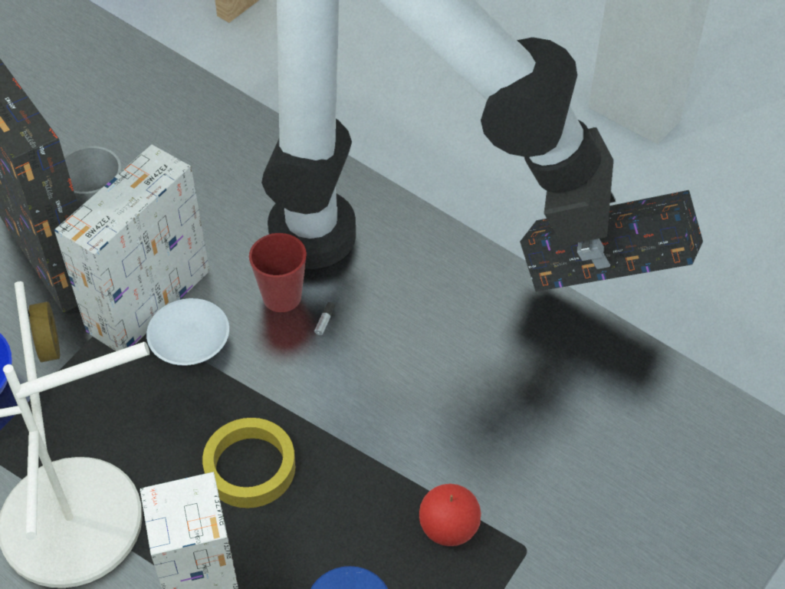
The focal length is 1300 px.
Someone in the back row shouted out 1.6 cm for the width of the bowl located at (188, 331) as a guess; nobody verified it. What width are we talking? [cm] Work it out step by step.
Distance from the camera: about 153.3 cm
Endpoints: (147, 331), (228, 331)
Size in the image = 228 - 147 = 81 px
True size = distance from the camera * size in the image / focal length = 153.3 * 81 / 1300 = 9.6 cm
